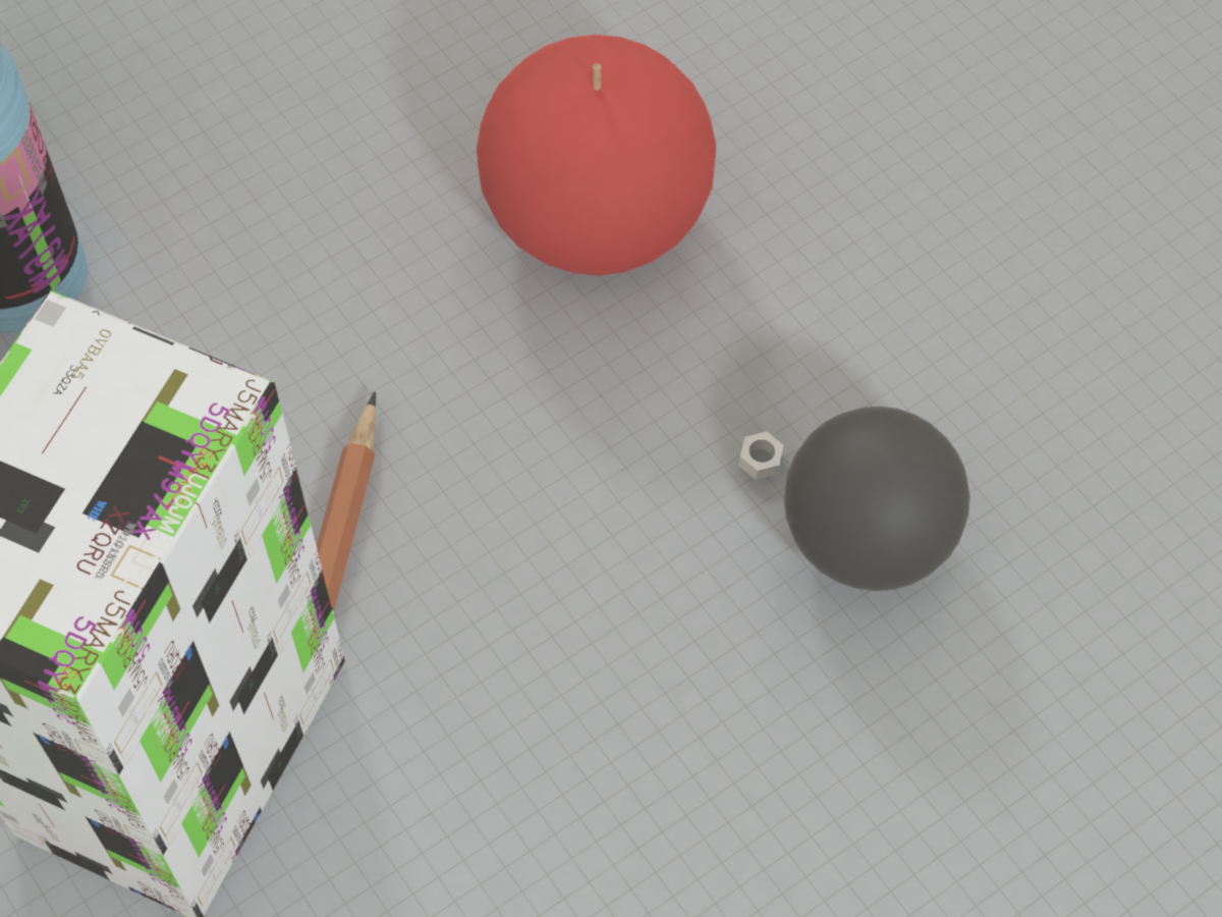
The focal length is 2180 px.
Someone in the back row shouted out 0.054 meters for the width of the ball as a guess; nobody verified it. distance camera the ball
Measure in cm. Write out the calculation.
True span ≈ 5.6 cm
Opposite edges: (784, 498), (969, 498)
Apparent span = 969 - 784 = 185 px
Distance from the camera = focal length × true span / apparent span = 2180 × 5.6 / 185 = 66.0 cm
